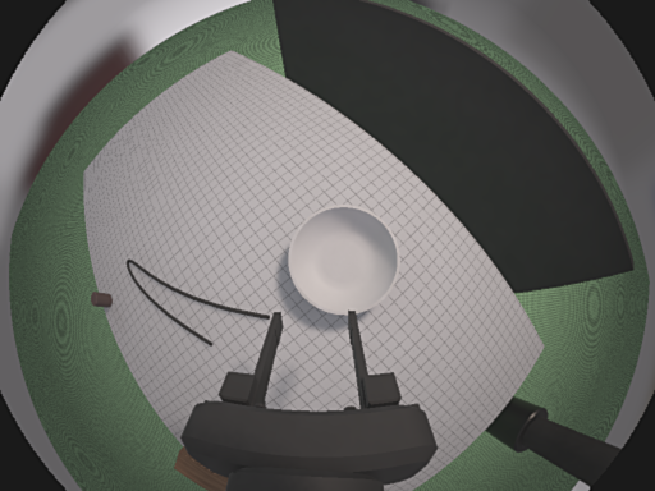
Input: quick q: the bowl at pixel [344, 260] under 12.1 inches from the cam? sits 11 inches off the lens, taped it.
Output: Yes.
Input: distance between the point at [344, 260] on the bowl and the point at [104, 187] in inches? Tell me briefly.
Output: It comes to 22.8 inches.
